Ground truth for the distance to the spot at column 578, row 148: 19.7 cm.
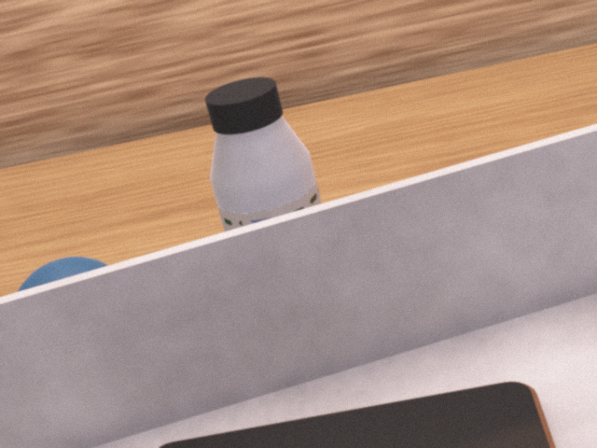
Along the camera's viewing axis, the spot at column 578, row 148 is 19.7 cm out.
